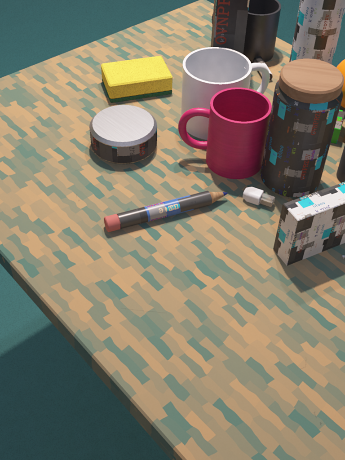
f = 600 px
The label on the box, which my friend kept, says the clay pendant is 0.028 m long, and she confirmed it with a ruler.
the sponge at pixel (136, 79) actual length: 0.098 m.
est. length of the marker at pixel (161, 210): 0.15 m.
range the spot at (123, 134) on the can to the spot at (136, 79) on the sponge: 0.132 m.
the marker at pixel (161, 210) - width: 0.017 m.
